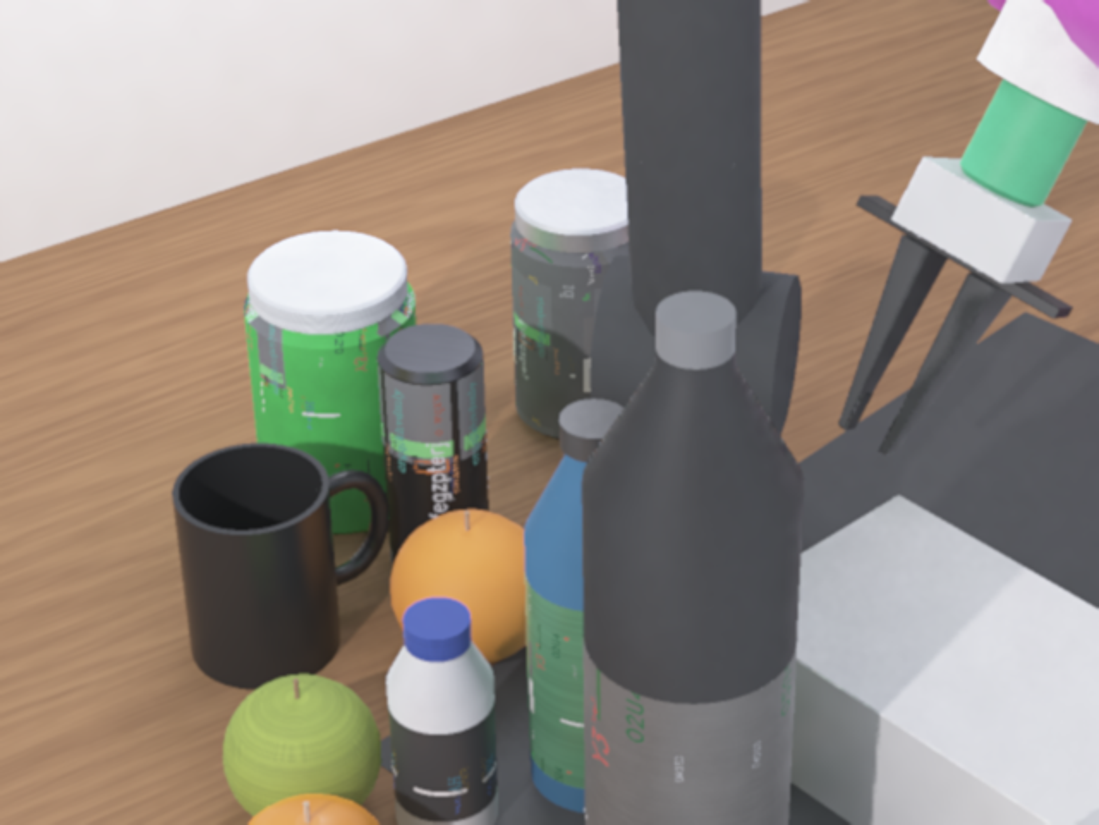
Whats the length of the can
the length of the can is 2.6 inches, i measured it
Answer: 2.6 inches.
